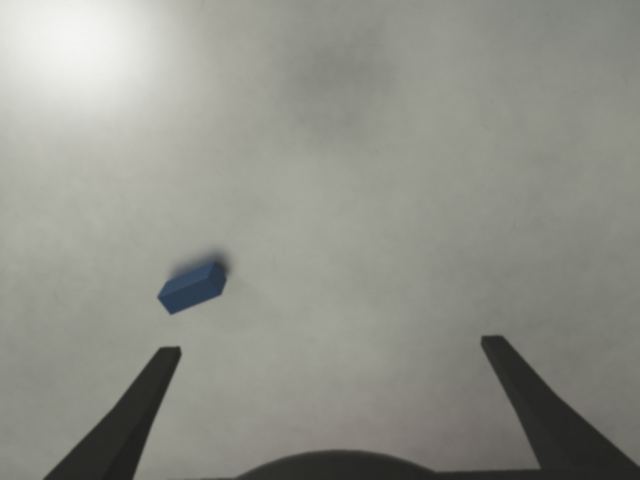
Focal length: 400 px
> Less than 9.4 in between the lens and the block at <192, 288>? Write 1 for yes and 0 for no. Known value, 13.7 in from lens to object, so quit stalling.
0
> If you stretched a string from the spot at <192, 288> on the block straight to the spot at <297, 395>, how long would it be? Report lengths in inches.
7.1 in
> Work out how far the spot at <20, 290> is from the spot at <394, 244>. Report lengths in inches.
Straight line: 13.8 in.
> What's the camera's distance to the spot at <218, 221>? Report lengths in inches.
That's 13.7 in.
